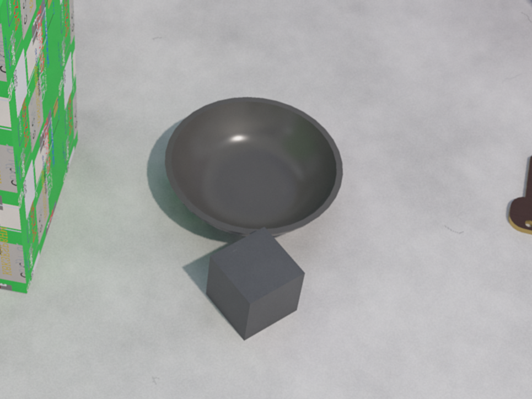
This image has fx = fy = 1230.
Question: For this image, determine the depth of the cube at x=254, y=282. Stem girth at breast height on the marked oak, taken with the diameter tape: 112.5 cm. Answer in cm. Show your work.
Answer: Real size ≈ 4.1 cm
Edges: (215, 305), (293, 259)
Size in pixels = √((293 - 215)² + (305 - 259)²) = 91 px
Distance from the camera = focal length · real size / size in pixels = 1230 · 4.1 / 91 = 55.4 cm
